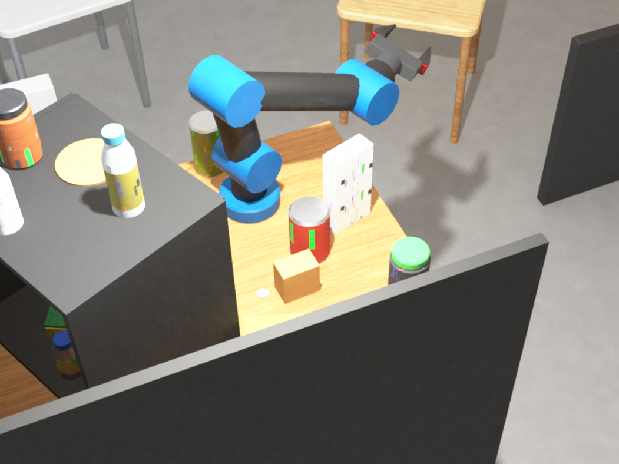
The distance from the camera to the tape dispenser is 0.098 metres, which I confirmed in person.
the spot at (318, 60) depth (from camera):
3.6 metres.
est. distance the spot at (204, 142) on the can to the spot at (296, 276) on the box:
0.4 metres.
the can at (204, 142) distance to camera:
1.9 metres.
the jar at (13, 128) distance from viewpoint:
1.4 metres.
